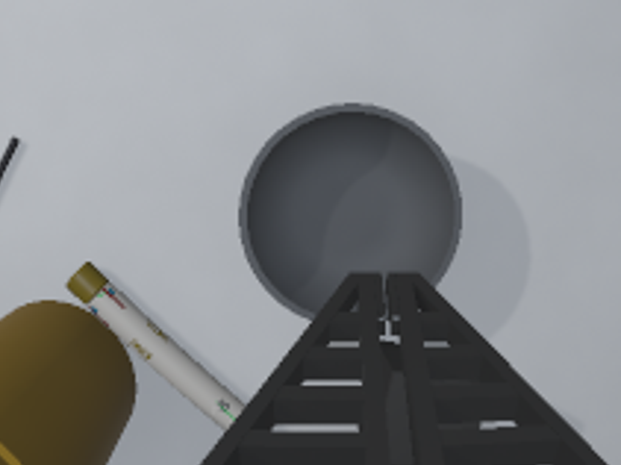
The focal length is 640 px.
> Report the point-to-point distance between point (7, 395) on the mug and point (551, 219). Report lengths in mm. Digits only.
219
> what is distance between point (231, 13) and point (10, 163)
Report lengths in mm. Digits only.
110
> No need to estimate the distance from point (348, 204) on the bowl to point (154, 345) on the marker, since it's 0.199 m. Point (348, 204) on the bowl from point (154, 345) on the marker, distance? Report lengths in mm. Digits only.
199
